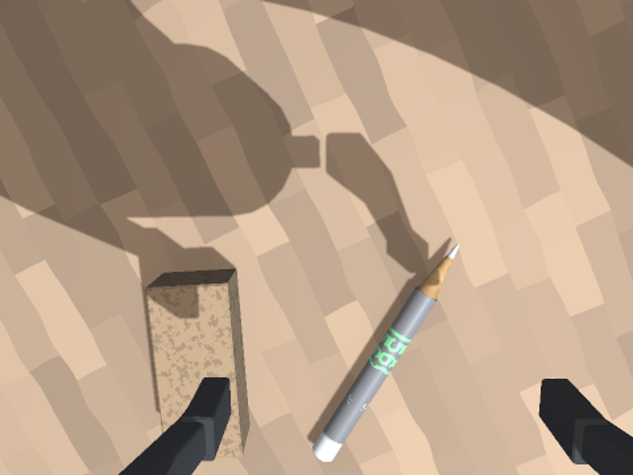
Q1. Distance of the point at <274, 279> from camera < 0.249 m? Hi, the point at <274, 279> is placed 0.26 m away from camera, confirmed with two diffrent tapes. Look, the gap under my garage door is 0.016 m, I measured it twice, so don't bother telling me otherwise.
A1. No

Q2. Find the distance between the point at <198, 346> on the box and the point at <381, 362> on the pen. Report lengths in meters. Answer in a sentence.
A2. The Euclidean distance from the point at <198, 346> on the box to the point at <381, 362> on the pen measures 0.086 m.

